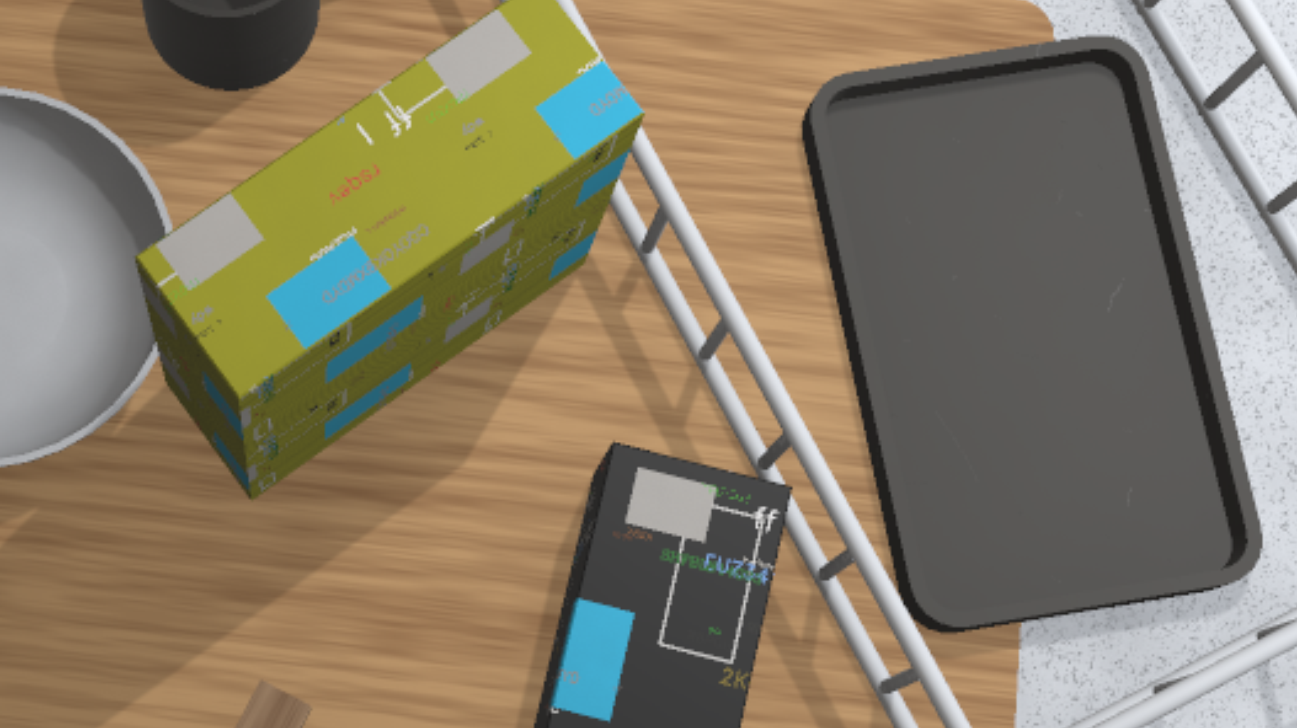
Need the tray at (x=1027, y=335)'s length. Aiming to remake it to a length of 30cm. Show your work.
Distance ≈ 107.3 cm
Endpoints: (972, 54), (1090, 609)
Span in pixels = √((1090 - 972)² + (609 - 54)²) = 567 px
Focal length ≈ 2710 px
Physical span = distance · span in pixels / focal length = 107.3 · 567 / 2710 = 22.4 cm
